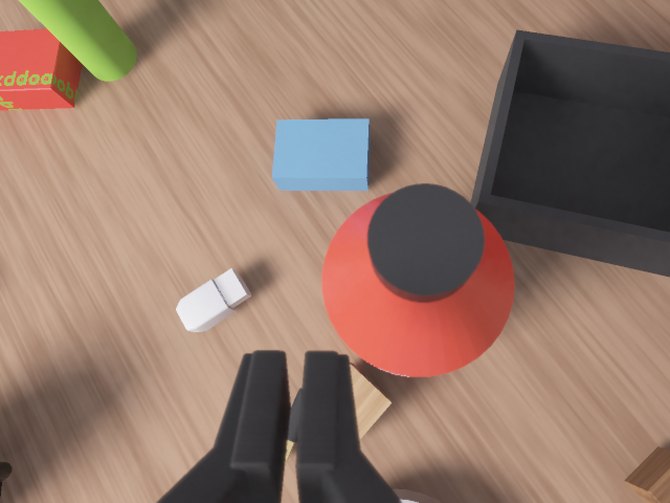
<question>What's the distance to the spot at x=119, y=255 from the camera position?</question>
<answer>33.4 cm.</answer>
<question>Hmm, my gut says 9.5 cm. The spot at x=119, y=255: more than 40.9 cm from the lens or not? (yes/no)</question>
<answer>No.</answer>
